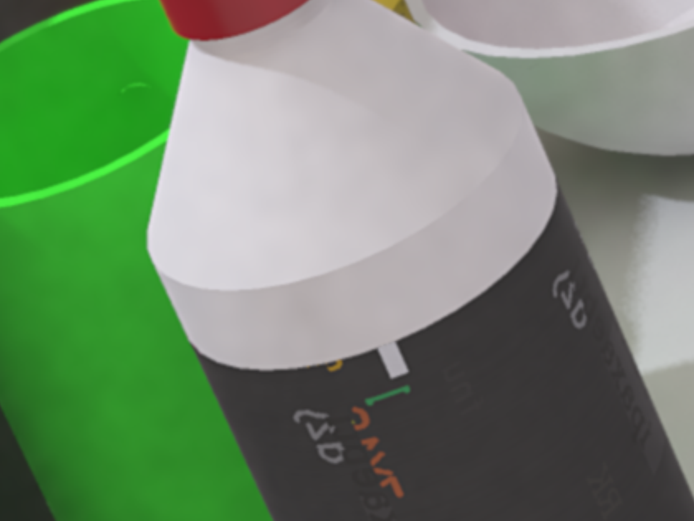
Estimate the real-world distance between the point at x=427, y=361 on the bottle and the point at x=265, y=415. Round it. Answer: 3 cm
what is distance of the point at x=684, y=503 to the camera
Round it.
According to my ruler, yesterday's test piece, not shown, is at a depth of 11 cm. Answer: 123 cm
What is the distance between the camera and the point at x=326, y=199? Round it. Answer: 118 cm
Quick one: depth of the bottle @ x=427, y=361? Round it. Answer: 119 cm
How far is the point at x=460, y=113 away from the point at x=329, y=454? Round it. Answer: 6 cm
